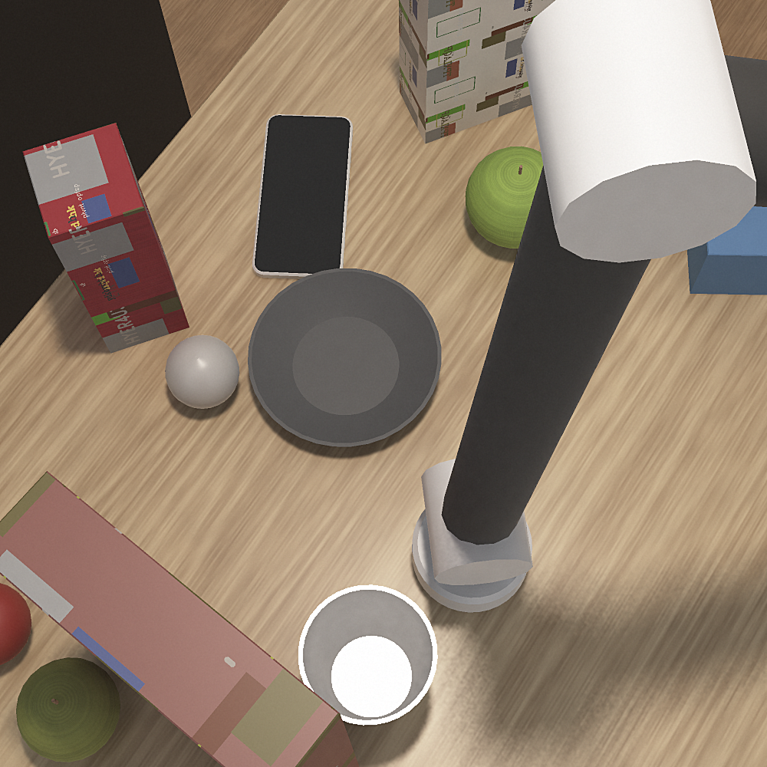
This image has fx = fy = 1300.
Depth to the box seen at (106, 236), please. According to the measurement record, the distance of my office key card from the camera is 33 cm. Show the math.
Actual size ≈ 6.8 cm
Edge pixels: (59, 256), (152, 221)
Size in the image = √((152 − 59)² + (256 − 221)²) = 99 px
Distance = focal length × actual size / size in the image = 1300 × 6.8 / 99 = 89.3 cm
